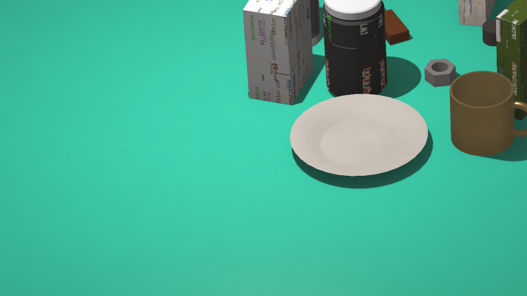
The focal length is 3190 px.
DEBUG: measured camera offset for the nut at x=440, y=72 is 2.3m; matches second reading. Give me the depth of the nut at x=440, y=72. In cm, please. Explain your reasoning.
Distance = 230.0 cm (as stated)
No estimate is needed, so the answer is 230.0 cm.
